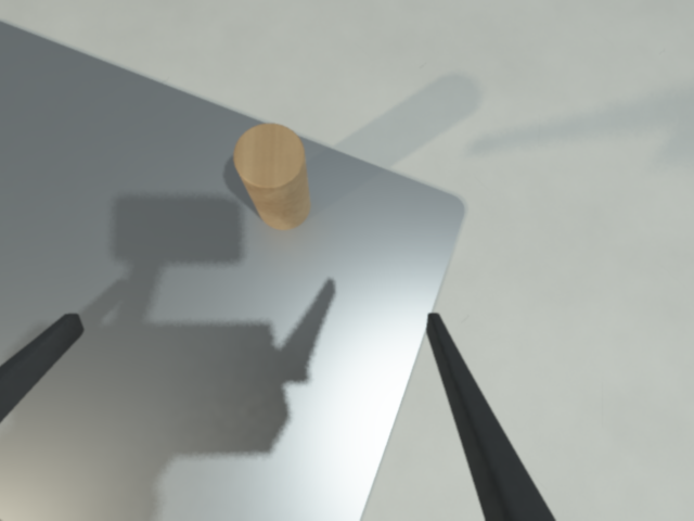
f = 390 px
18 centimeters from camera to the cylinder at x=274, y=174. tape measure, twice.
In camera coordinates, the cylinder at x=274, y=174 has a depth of 18 centimeters.
